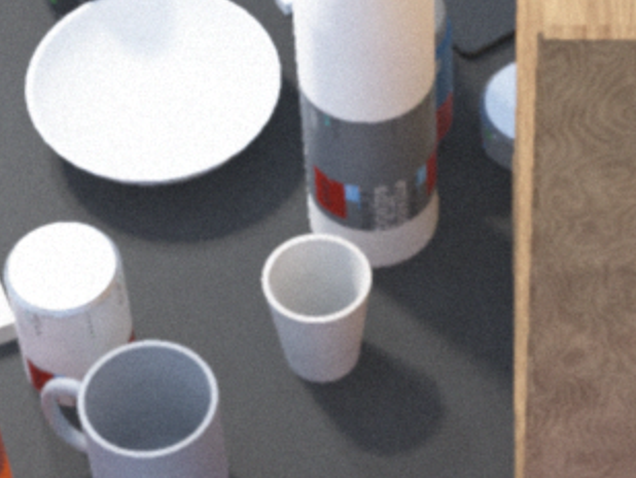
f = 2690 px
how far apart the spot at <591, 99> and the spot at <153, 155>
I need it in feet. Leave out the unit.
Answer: 2.4
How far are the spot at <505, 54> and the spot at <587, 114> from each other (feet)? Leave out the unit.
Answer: 2.4
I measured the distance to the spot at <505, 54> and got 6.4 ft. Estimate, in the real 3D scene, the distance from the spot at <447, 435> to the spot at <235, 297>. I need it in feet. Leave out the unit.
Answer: 0.6
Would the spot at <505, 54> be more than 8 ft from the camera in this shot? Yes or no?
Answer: no
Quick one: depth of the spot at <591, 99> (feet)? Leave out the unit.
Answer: 4
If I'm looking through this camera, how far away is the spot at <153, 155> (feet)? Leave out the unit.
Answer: 6.2
